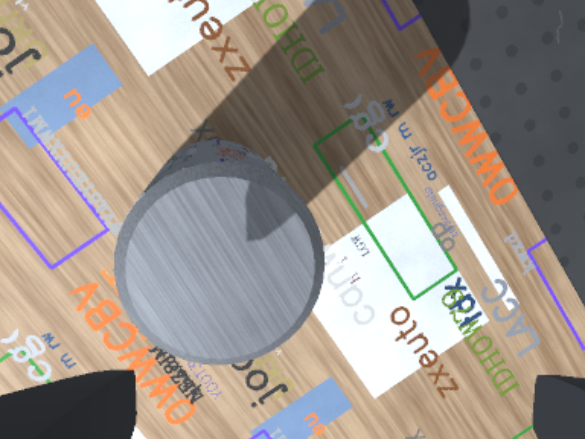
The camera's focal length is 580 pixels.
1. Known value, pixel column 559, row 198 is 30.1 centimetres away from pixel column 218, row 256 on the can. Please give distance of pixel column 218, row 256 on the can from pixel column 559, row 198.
30.1 centimetres
